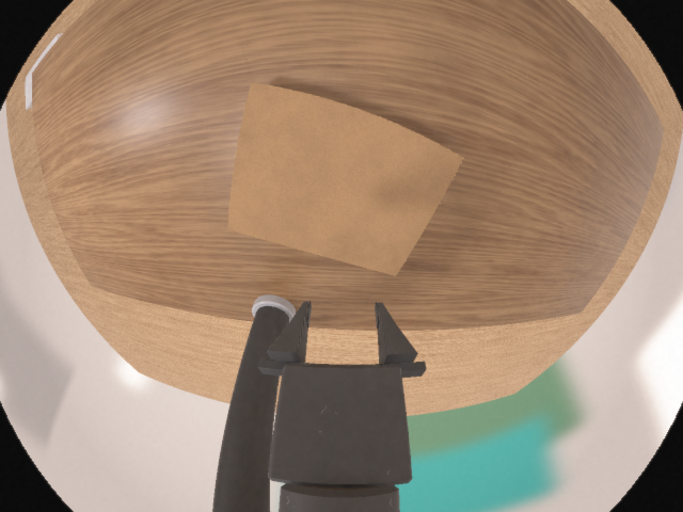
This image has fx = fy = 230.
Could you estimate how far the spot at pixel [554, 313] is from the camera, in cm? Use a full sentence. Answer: The depth of the spot at pixel [554, 313] is 50 cm.
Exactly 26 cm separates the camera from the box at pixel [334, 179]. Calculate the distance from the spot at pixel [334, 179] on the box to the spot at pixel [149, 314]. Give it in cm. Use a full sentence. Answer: A straight line from the spot at pixel [334, 179] on the box to the spot at pixel [149, 314] would be 281.2 cm long.
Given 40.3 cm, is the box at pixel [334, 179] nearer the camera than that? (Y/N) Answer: Y
